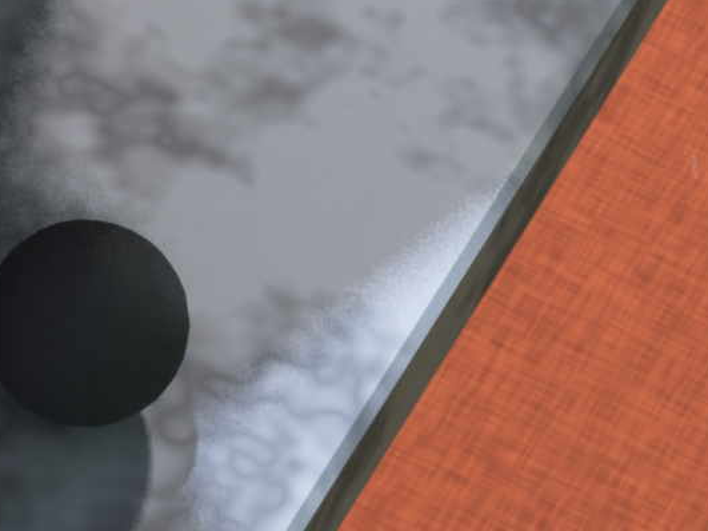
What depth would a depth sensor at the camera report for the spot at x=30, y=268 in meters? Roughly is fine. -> About 0.79 m.
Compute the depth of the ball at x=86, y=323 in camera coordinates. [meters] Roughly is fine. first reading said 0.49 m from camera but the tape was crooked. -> About 0.79 m.
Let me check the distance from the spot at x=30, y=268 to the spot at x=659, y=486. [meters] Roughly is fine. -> About 0.86 m.
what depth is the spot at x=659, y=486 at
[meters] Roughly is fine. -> About 1.64 m.
